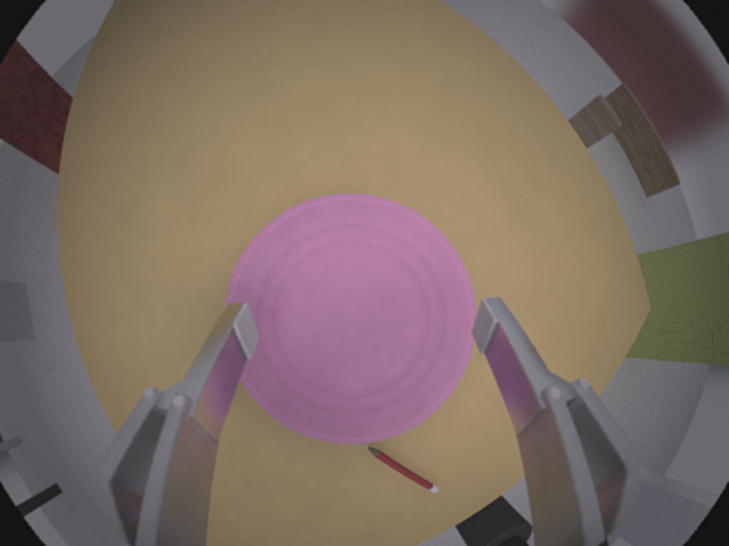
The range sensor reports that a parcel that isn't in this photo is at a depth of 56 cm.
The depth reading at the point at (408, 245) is 21 cm.
